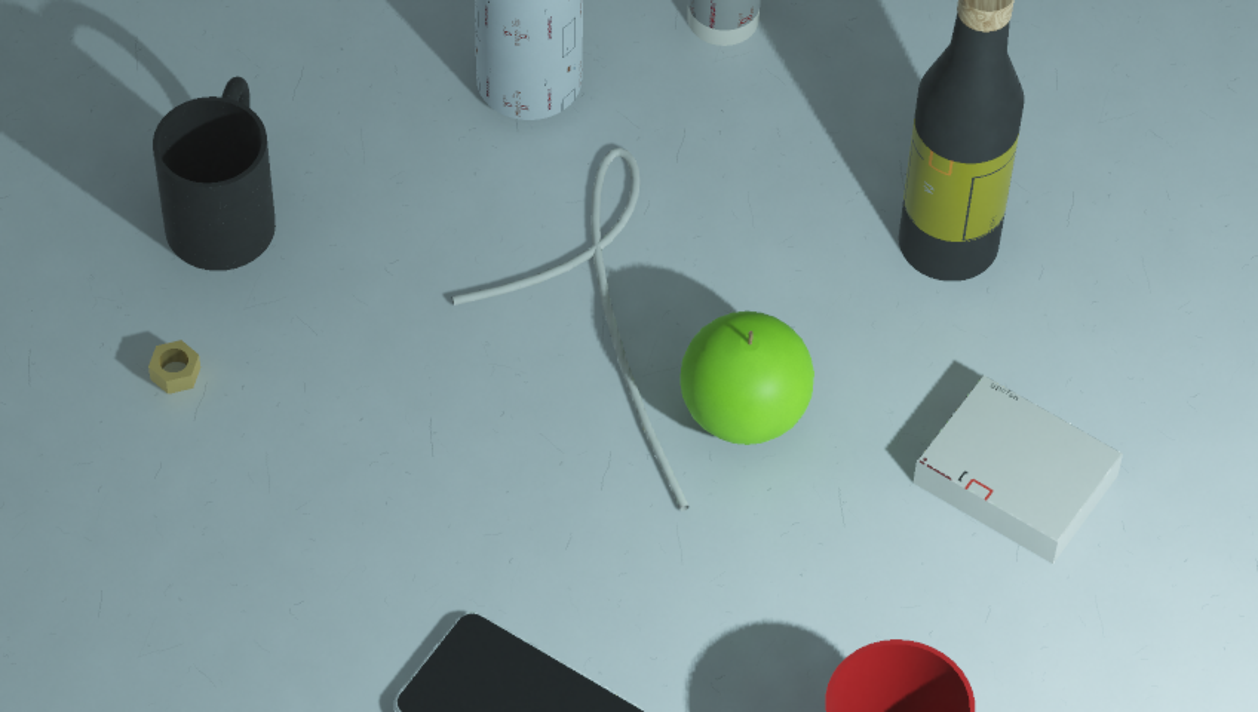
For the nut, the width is 0.03 m.
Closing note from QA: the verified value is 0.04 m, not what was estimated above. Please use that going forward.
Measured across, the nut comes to 0.04 m.
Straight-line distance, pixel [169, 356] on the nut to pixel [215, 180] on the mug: 0.18 m.
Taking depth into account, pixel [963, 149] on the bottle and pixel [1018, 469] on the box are 0.25 m apart.
